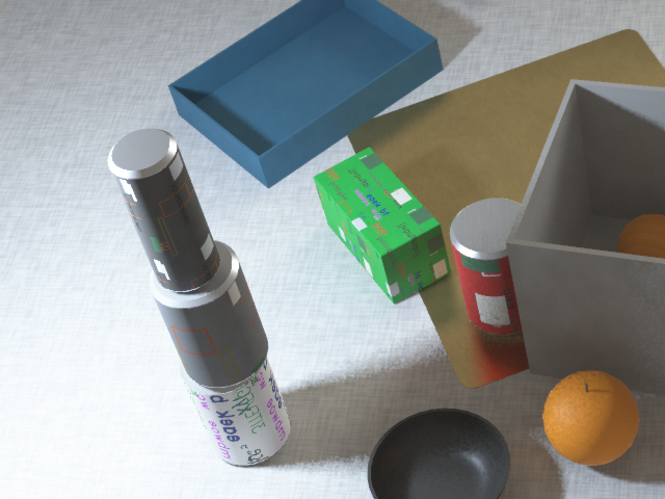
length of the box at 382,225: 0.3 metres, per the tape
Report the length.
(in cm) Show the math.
Actual span ≈ 30.0 cm (given)
So the length is 30.0 cm.
